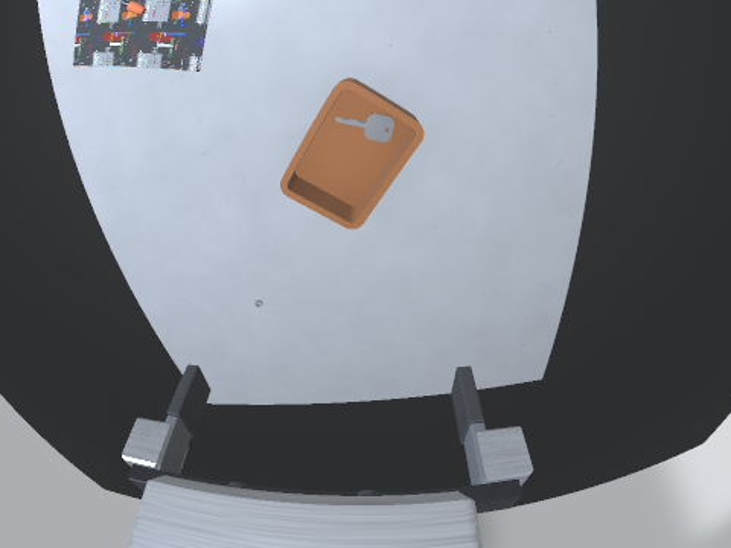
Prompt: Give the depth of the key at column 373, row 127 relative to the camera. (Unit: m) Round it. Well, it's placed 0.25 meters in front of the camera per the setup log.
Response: 0.25 meters

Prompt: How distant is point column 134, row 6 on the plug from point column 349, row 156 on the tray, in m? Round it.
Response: 0.21 meters

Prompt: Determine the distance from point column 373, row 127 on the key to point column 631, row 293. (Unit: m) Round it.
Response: 1.4 meters

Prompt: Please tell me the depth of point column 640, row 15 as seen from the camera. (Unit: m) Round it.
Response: 0.61 meters

